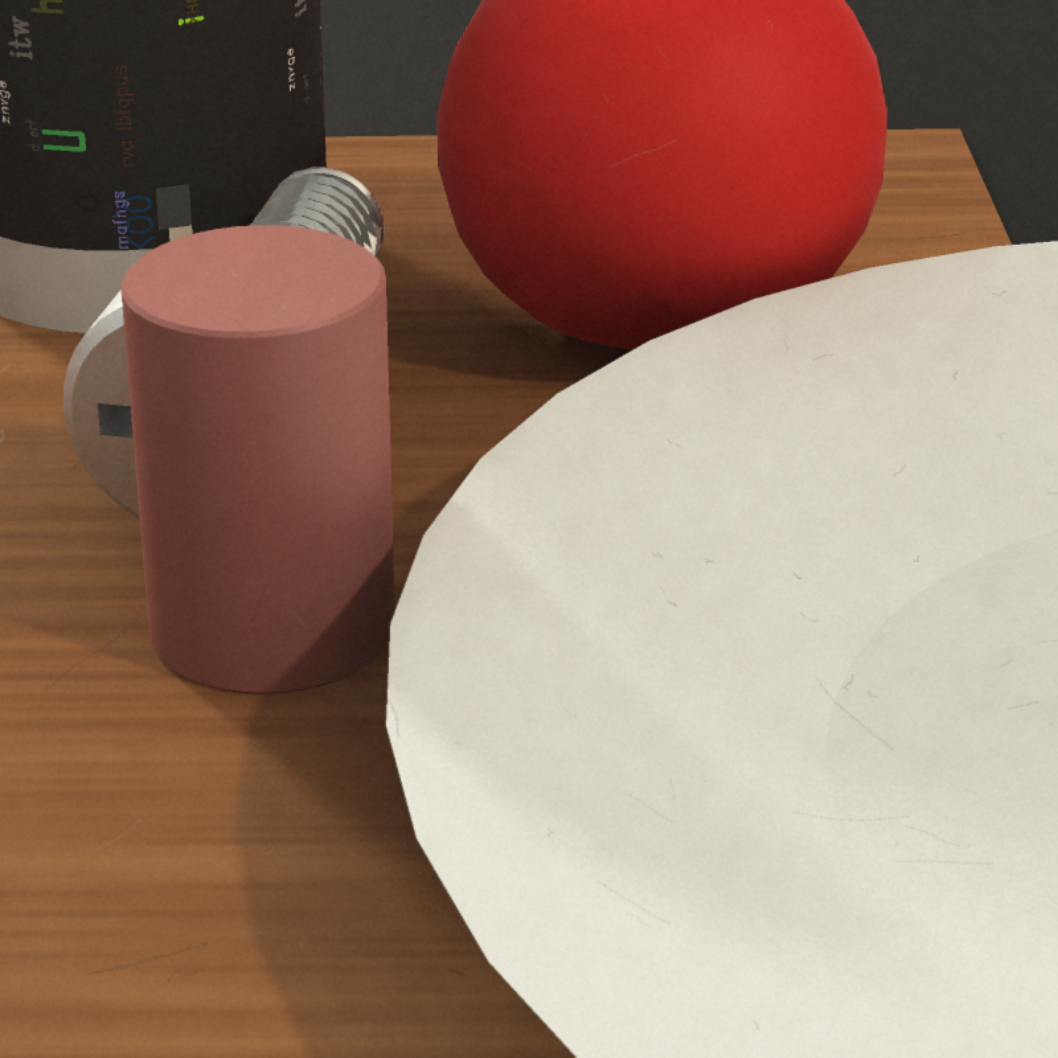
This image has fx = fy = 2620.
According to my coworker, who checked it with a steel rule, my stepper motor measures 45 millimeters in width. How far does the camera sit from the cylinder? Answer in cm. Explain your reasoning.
True size: about 3.2 cm
Endpoints: (135, 464), (390, 454)
Apparent size = sqrt((390 - 135)^2 + (464 - 454)^2) = 255 px
Distance = focal length * true size / apparent size = 2620 * 3.2 / 255 = 32.9 cm
